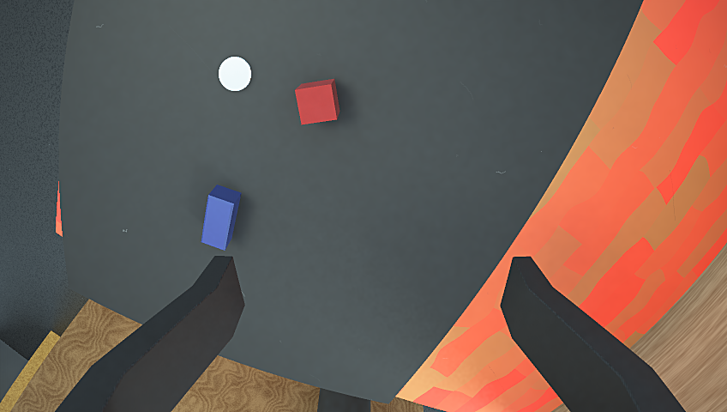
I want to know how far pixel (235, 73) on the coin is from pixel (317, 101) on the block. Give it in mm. 68
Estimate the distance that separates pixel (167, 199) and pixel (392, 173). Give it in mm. 191
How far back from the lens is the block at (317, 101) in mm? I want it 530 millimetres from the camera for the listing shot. 233
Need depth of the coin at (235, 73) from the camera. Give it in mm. 244
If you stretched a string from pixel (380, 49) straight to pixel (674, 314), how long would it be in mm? 493
